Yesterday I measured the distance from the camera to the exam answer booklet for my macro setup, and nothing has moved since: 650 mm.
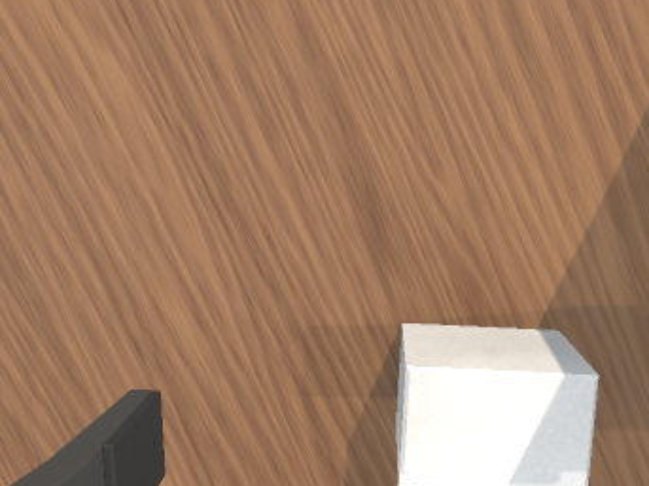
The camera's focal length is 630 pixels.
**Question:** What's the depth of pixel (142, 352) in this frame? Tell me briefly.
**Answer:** 162 mm or so.

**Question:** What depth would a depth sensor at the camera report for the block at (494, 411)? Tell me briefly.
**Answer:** Approximately 124 mm.

